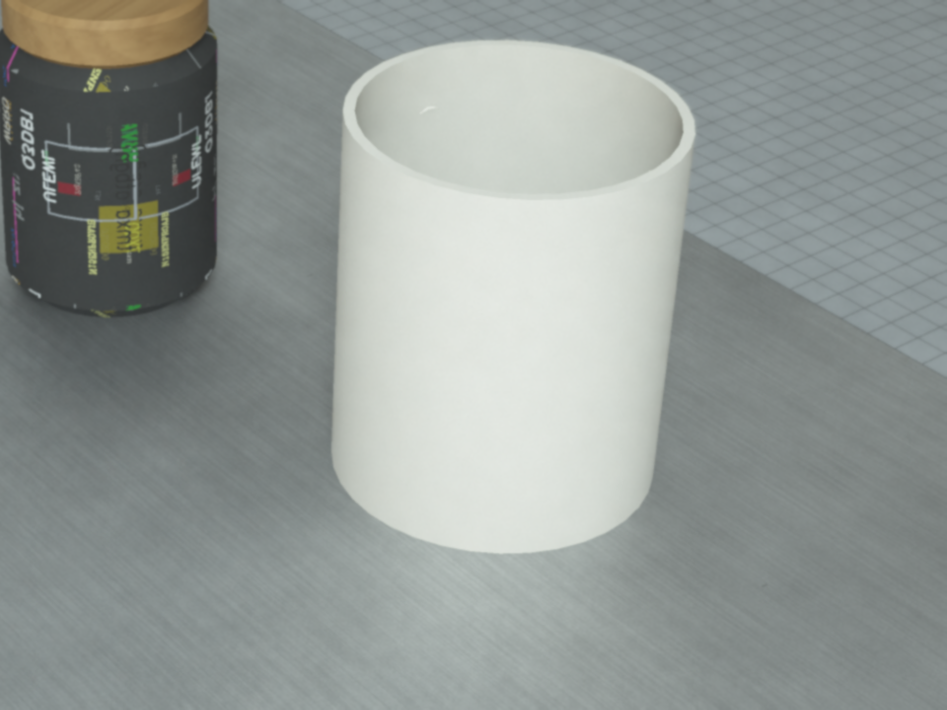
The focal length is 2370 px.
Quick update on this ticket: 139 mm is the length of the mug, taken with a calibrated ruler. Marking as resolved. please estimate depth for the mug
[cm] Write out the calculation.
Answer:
True span = 13.9 cm (your figure)
Opposite edges: (467, 549), (529, 41)
Apparent span = √((529 − 467)² + (549 − 41)²) = 512 px
Depth = focal length × true span ÷ apparent span = 2370 × 13.9 ÷ 512 = 64.3 cm
